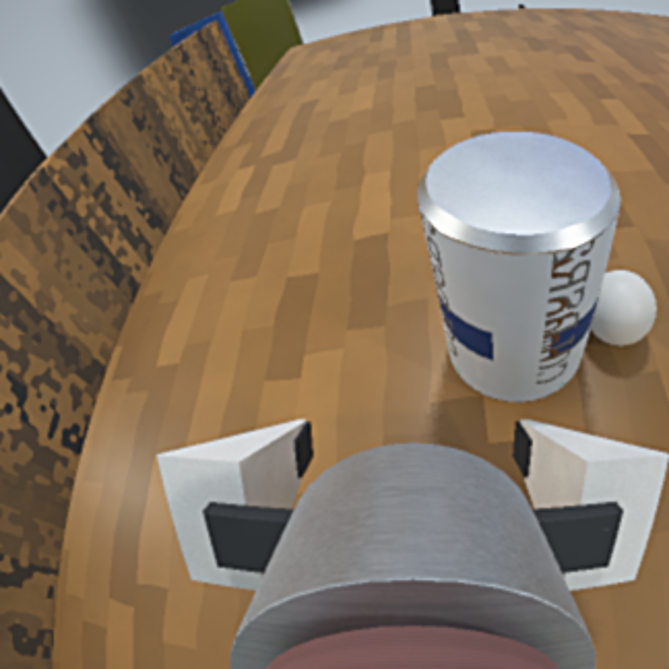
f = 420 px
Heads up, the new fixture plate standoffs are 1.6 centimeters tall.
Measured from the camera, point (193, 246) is 38 centimeters away.
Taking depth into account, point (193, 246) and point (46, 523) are 33 centimeters apart.
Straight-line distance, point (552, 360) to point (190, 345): 24 centimeters.
